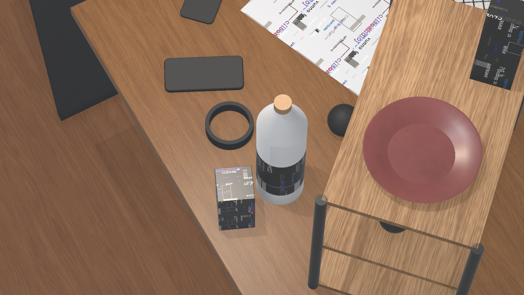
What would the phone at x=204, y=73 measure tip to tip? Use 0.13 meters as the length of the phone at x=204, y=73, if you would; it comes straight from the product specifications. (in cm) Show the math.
Physical span = 13.0 cm (from the question)
No estimate is needed, so the answer is 13.0 cm.
